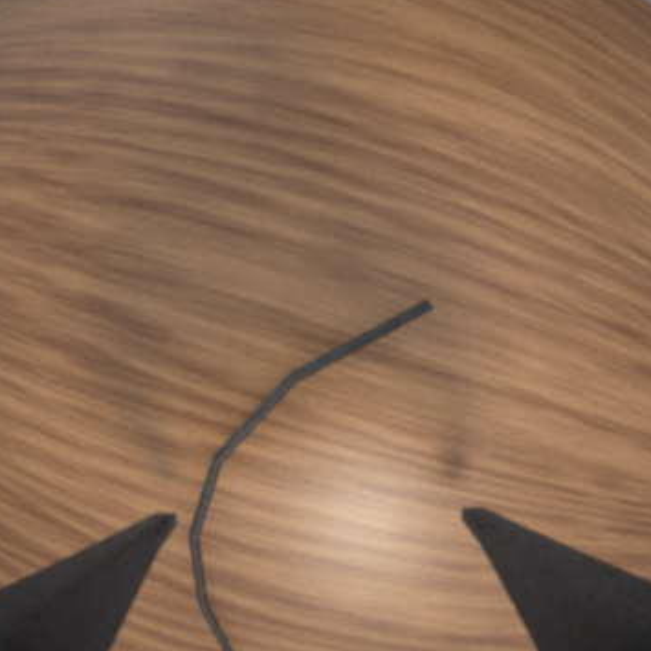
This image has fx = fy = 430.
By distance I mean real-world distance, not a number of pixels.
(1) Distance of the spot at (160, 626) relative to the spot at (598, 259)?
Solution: approx. 21.3 centimeters
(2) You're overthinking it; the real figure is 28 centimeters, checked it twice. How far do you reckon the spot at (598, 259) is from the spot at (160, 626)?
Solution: 28 centimeters
